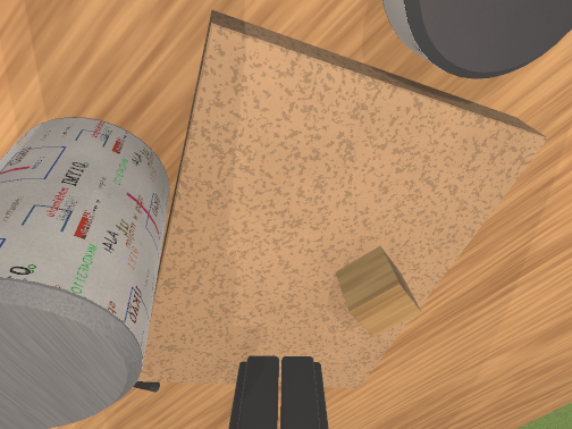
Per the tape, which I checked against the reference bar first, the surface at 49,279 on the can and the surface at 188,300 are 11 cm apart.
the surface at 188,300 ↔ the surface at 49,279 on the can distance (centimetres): 11
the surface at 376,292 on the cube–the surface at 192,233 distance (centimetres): 8.9
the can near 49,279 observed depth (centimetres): 9.5
